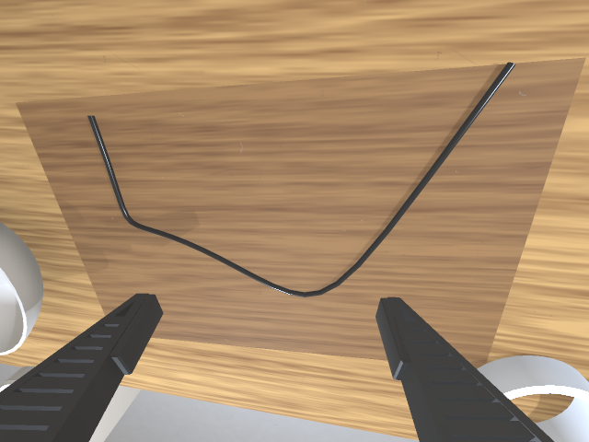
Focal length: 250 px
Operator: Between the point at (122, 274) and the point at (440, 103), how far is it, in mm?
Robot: Looks like 279mm.
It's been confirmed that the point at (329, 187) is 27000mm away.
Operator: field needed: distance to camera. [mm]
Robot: 27000mm can't be right. It looks like about 171mm.
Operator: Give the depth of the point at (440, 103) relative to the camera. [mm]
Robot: 143mm, roughly.
